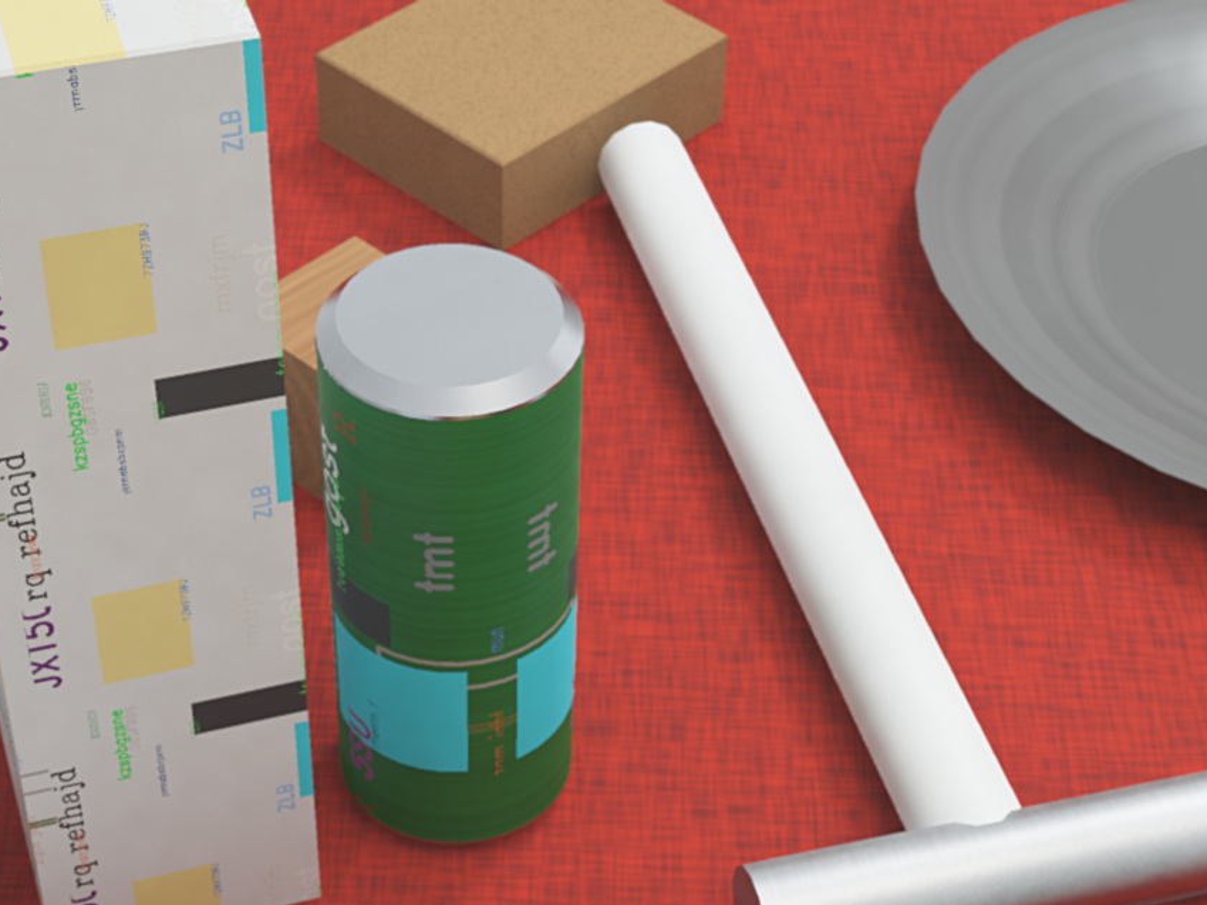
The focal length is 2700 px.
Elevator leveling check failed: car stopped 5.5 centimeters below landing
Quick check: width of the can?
Around 5.2 centimeters across.
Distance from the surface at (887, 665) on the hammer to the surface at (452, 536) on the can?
About 12.8 centimeters apart.
